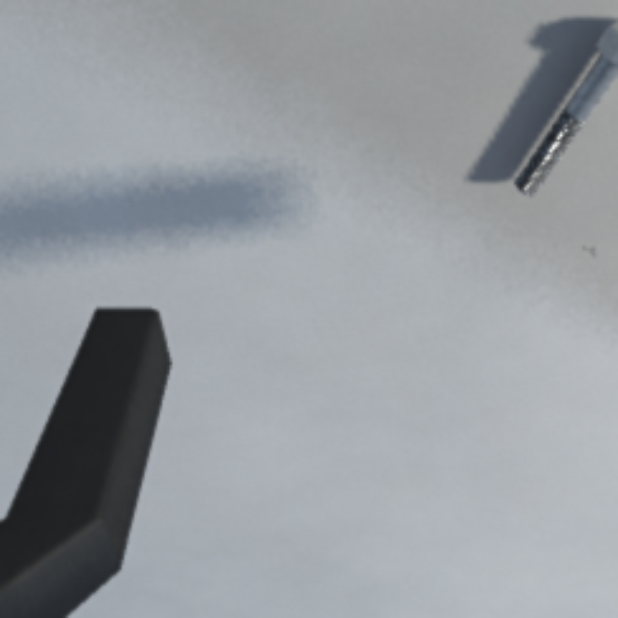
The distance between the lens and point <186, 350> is 0.184 m.
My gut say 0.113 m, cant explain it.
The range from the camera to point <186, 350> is 0.184 m.
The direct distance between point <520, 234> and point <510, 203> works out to 0.007 m.
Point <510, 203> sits 0.152 m from the camera.
